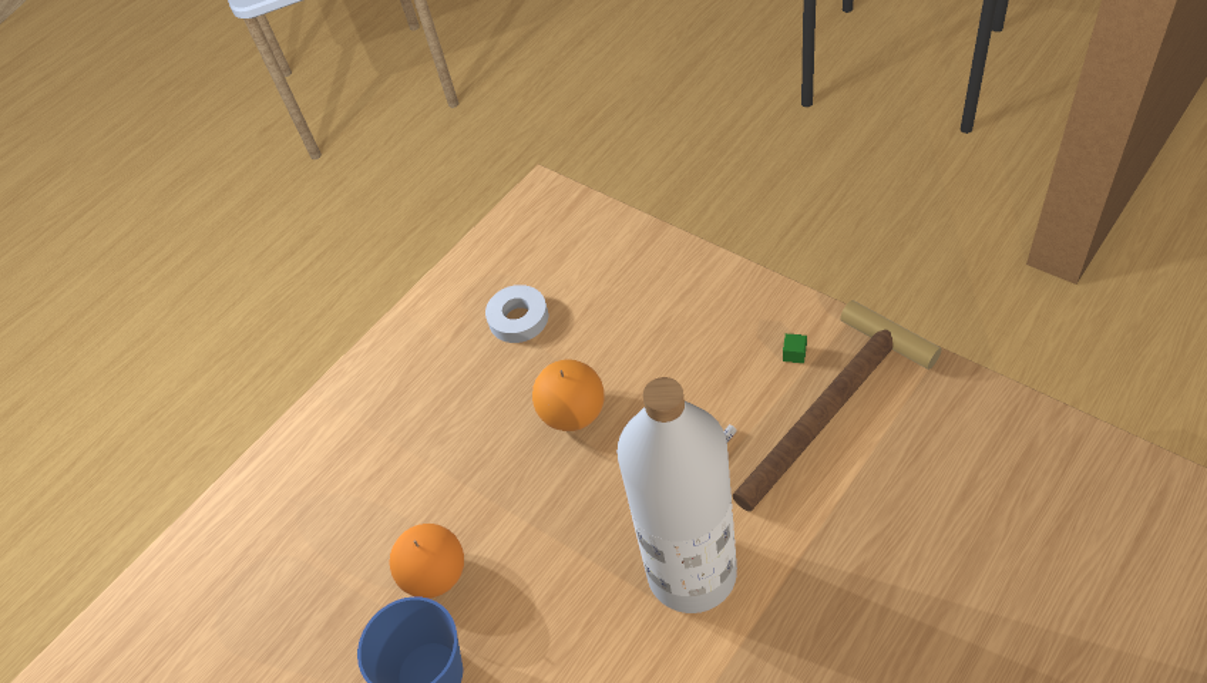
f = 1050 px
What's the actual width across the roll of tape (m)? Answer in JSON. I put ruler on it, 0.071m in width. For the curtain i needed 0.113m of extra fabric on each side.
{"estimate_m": 0.071}
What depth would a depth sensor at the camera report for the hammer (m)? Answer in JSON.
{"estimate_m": 1.086}
